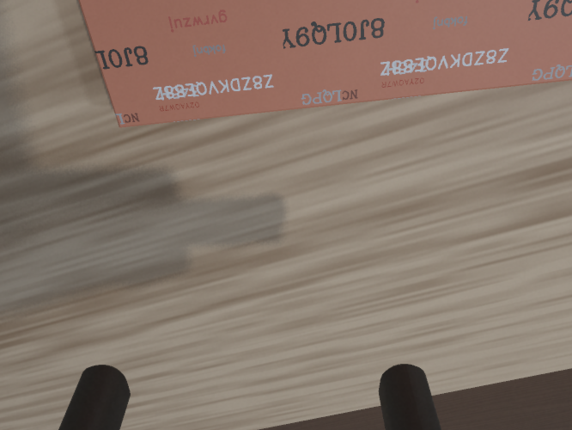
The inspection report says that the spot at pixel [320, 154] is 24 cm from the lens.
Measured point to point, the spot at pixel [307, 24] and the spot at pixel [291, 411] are 28.2 cm apart.
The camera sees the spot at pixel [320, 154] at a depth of 24 cm.
